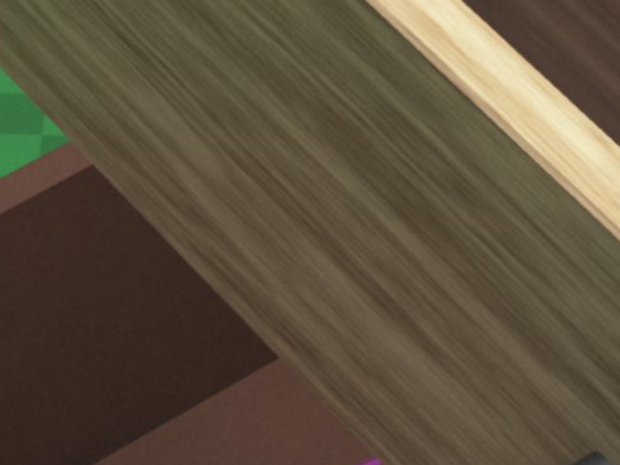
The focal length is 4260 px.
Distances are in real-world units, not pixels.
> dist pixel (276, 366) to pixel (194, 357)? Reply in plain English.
Roughly 0.026 metres in a straight line.
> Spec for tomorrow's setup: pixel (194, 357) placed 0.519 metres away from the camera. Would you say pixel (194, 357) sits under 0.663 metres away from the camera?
No.
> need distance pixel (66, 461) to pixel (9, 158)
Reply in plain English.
roughly 0.257 metres
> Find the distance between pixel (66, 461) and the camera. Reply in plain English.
The camera is 0.906 metres from pixel (66, 461).
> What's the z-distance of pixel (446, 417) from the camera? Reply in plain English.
It's 0.723 metres away.
